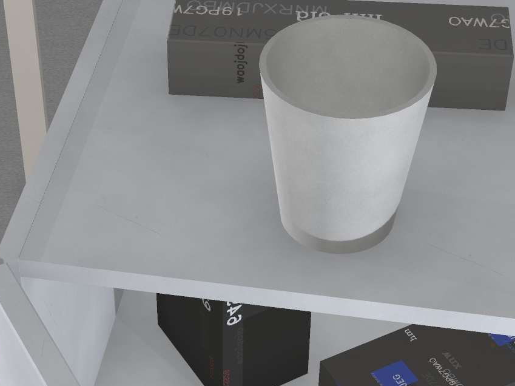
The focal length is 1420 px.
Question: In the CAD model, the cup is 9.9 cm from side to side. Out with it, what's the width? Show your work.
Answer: Physical size = 9.9 cm, as given
There's nothing to calculate: the width is 9.9 cm.
